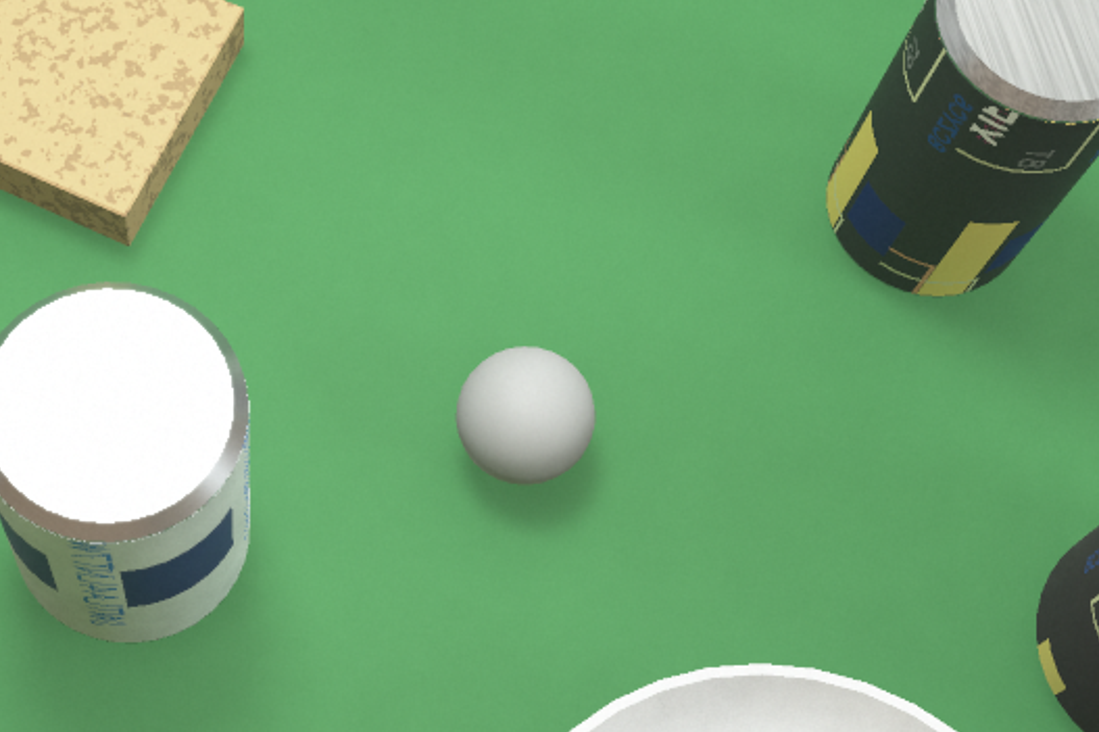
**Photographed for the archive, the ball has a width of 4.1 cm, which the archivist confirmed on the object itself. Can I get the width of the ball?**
Using the given value, 4.1 cm.

